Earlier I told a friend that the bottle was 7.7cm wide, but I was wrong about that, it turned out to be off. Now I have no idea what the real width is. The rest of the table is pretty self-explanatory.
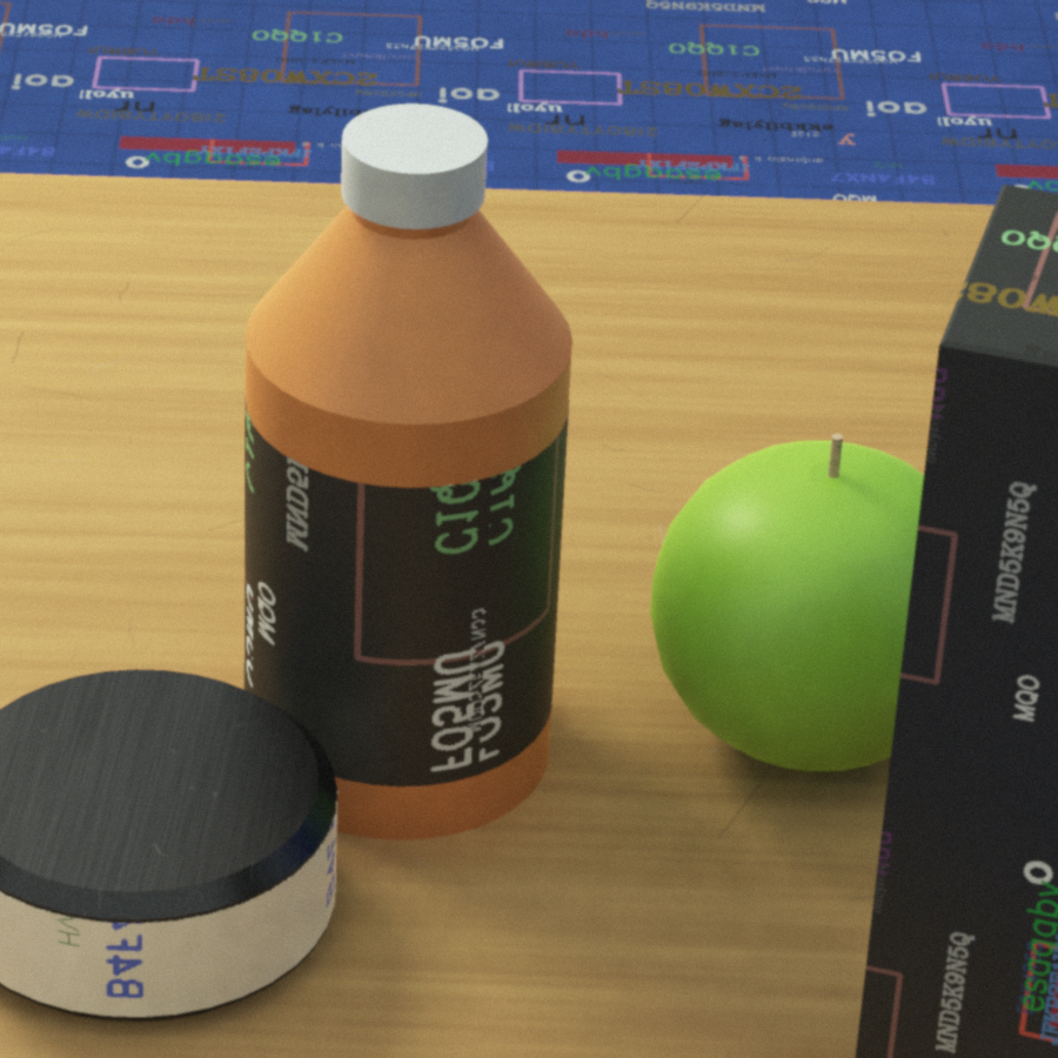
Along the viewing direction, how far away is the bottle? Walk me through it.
Actual size: about 6.9 cm
Opposite edges: (244, 469), (564, 475)
Apparent size = sqrt((564 - 244)^2 + (475 - 469)^2) = 320 px
Focal length: about 3950 px
Depth = focal length * actual size / apparent size = 3950 * 6.9 / 320 = 85.2 cm
